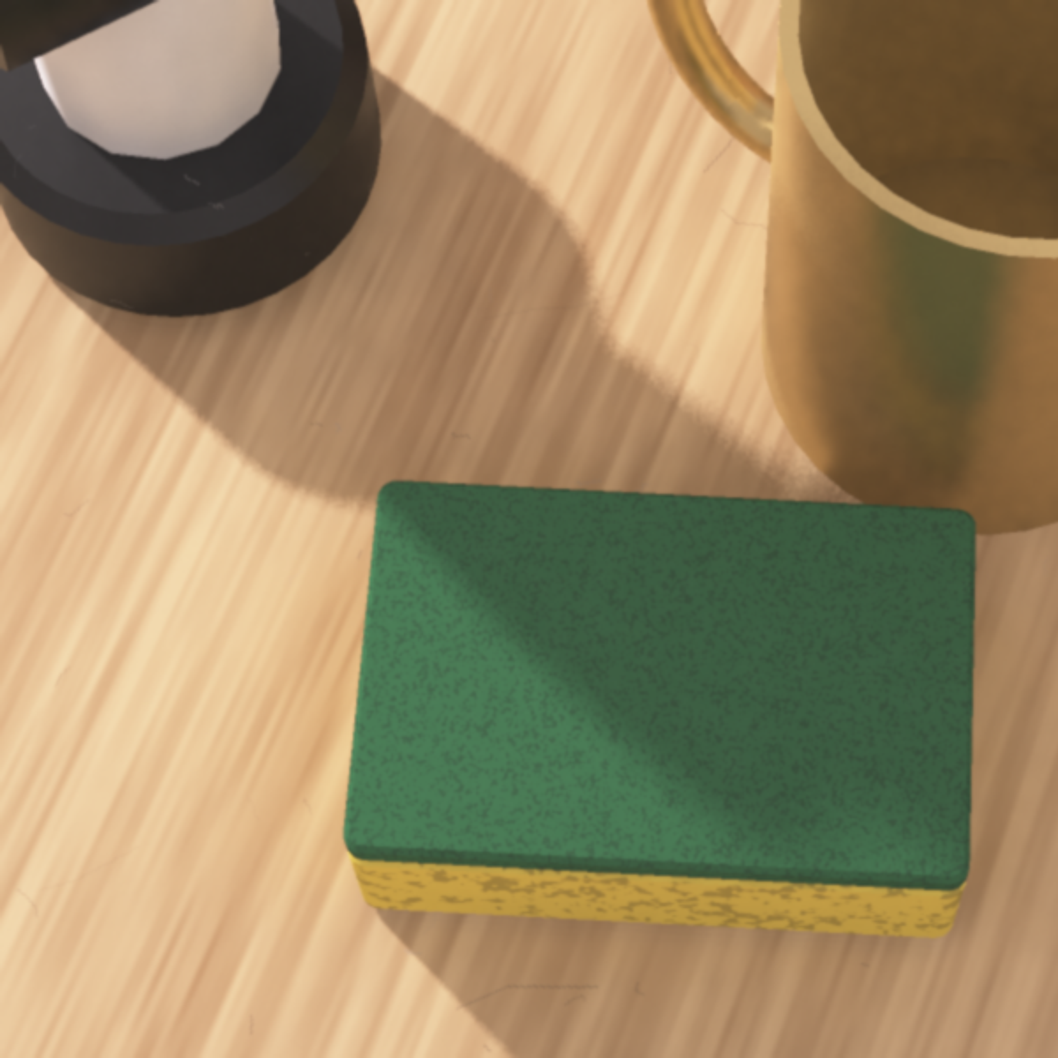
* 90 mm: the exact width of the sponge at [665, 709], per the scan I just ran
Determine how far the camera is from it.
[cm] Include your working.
Physical span = 9.0 cm, as given
Edges: (359, 692), (971, 724)
Apparent span = √((971 − 359)² + (724 − 692)²) = 613 px
Focal length ≈ 3060 px
Depth = focal length × physical span / apparent span = 3060 × 9.0 / 613 = 44.9 cm
